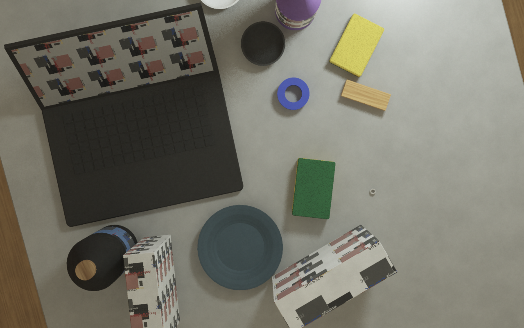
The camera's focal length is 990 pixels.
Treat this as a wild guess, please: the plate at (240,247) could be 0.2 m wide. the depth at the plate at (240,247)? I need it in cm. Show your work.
Real size: about 15.7 cm
Endpoints: (197, 247), (282, 247)
Size in pixels = 282 - 197 = 85 px
Depth = focal length * real size / size in pixels = 990 * 15.7 / 85 = 182.9 cm
